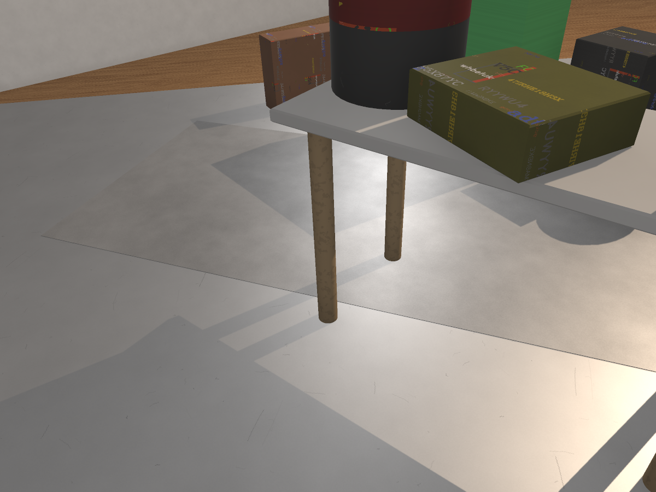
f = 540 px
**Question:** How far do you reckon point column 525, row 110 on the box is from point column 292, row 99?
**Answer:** Approx. 13.5 cm.

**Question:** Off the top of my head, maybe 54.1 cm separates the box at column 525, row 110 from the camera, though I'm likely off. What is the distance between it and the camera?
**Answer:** Approx. 21.6 cm.

